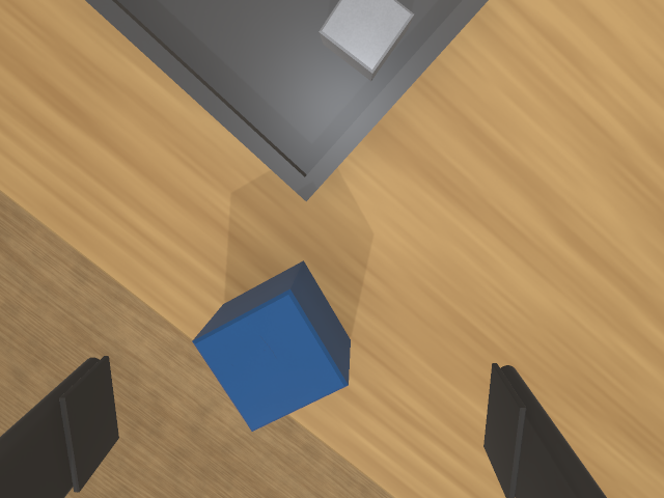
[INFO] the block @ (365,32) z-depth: 17.1 cm
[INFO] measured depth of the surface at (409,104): 20.2 cm
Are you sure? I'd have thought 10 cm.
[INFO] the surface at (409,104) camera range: 20.2 cm
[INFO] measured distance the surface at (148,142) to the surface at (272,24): 7.7 cm
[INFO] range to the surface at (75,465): 9.4 cm
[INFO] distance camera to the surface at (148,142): 21.3 cm
